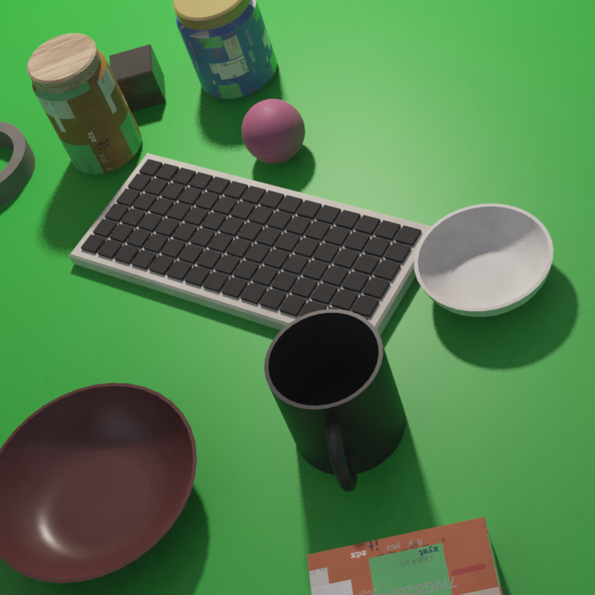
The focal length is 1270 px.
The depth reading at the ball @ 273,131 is 1099 mm.
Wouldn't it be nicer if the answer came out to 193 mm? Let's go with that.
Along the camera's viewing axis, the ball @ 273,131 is 1099 mm out.
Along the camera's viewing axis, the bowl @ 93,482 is 970 mm out.
